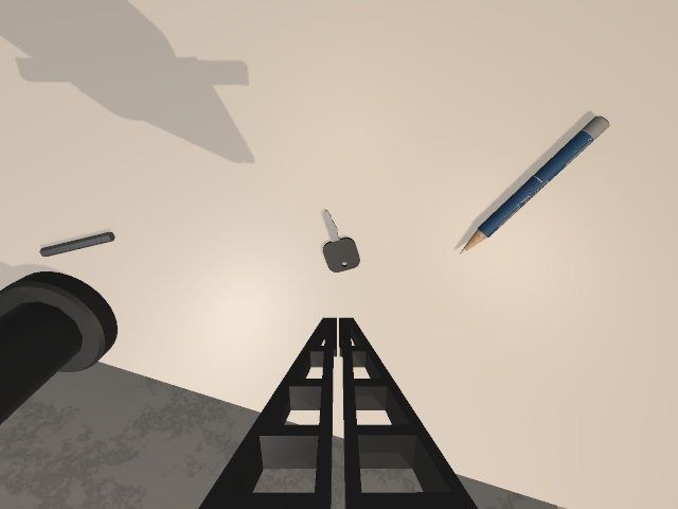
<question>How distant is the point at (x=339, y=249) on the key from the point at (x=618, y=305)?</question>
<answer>roughly 0.23 metres</answer>
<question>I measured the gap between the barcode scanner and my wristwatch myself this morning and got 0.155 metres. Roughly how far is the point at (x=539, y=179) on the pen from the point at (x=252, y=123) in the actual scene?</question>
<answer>roughly 0.195 metres</answer>
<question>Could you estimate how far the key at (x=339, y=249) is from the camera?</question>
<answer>roughly 0.261 metres</answer>
